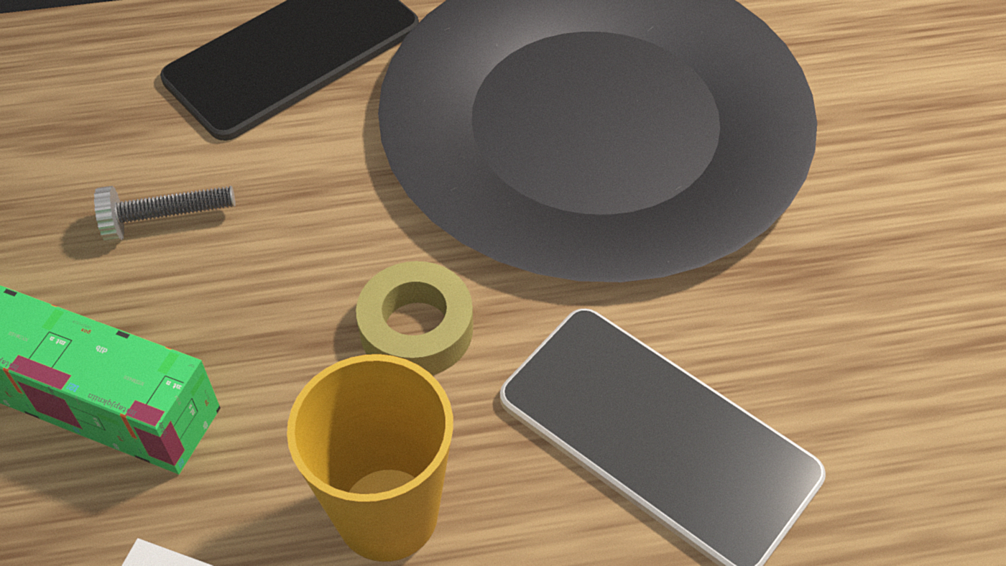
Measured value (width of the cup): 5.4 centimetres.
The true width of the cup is 5.4 centimetres.
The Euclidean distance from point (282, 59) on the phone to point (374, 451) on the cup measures 23.3 centimetres.
